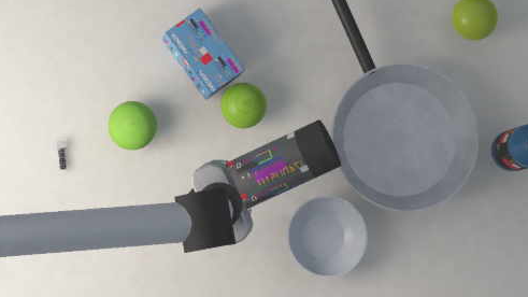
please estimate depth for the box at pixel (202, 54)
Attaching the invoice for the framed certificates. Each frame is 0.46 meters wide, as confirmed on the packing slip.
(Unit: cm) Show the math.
Real size ≈ 7.6 cm
Opposite edges: (183, 67), (222, 39)
Size in the image = √((222 − 183)² + (67 − 39)²) = 48 px
Focal length ≈ 1430 px
Depth = focal length × real size / size in the image = 1430 × 7.6 / 48 = 226.4 cm
